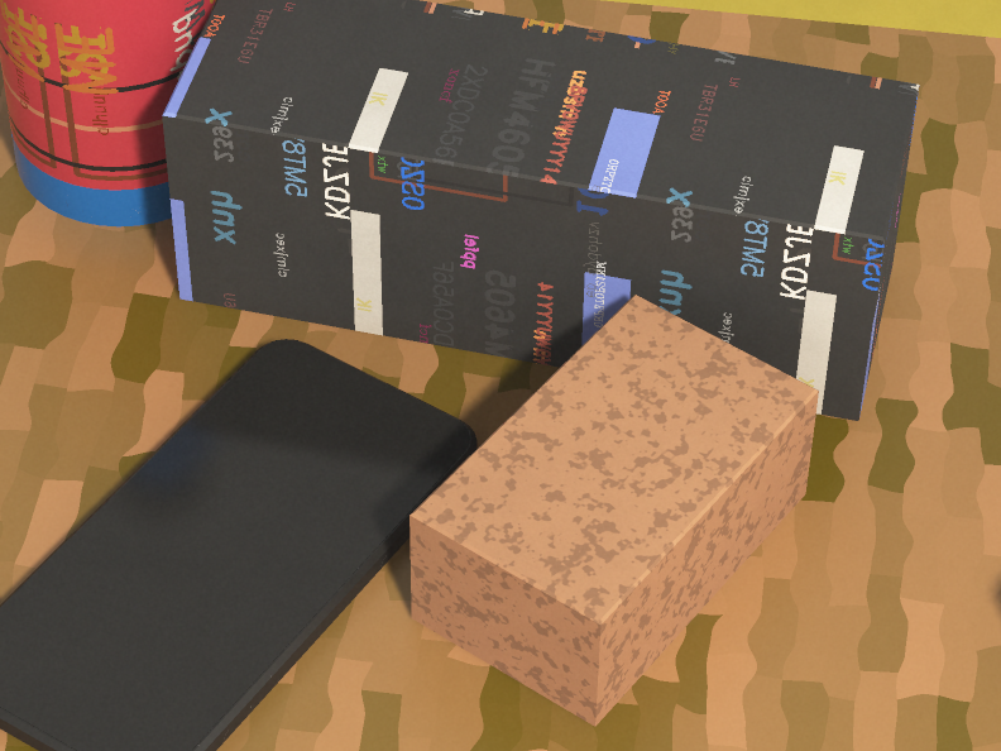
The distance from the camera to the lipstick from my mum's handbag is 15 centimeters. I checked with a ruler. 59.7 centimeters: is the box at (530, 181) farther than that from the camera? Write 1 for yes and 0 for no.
1
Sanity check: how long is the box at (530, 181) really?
20.6 centimeters
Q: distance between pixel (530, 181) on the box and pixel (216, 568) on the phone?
13.5 centimeters
